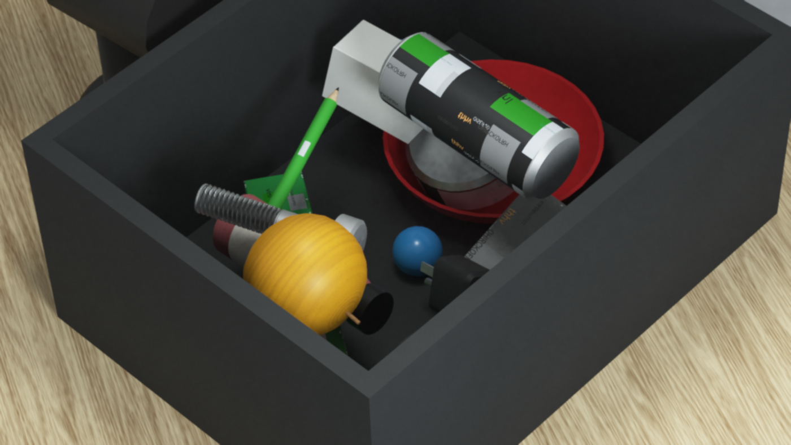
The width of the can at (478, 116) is 0.05m.
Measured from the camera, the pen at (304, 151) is 1.5m away.
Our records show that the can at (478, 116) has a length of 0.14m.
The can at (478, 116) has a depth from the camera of 1.45m.
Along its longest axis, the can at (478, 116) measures 0.14m.
